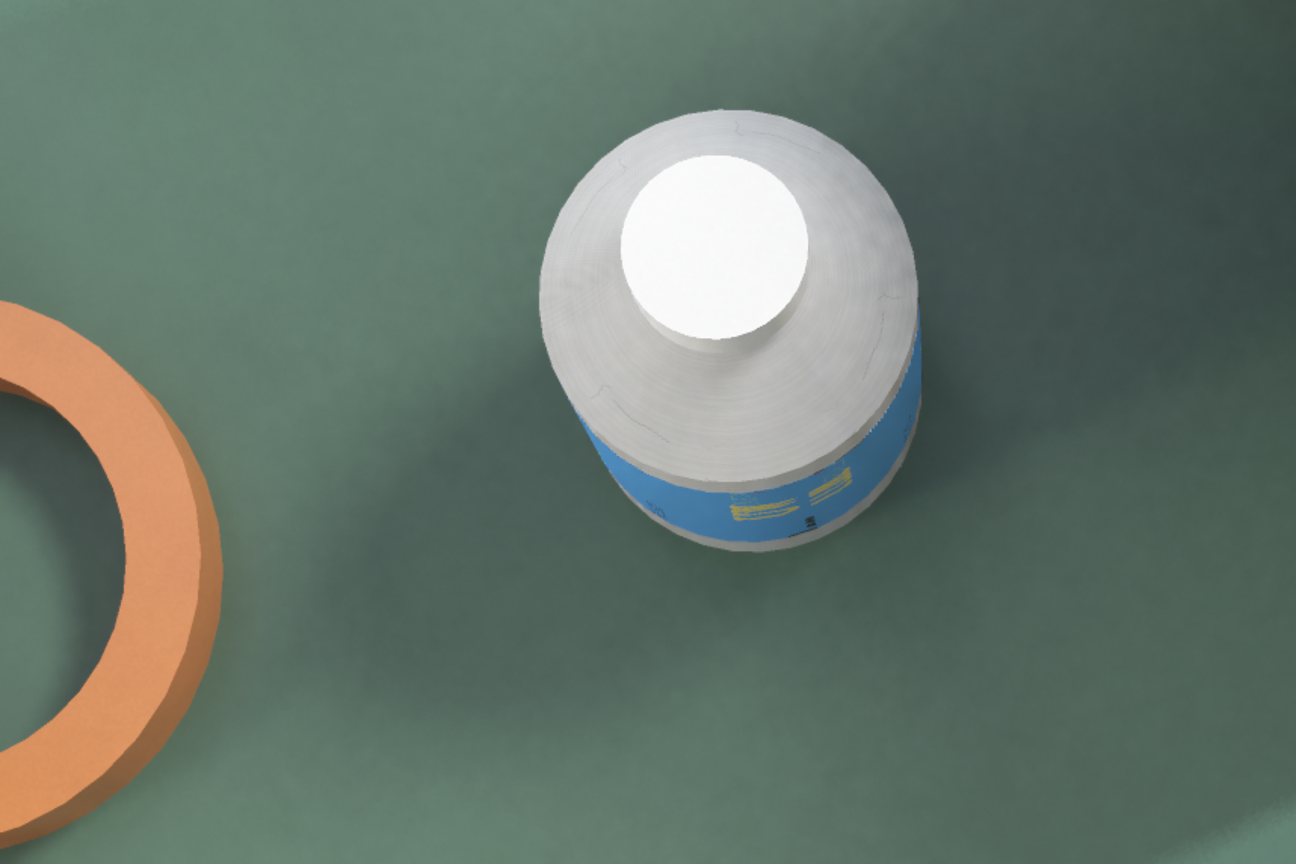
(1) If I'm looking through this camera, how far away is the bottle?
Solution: 0.664 meters
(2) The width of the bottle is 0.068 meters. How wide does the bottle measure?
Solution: 0.068 meters
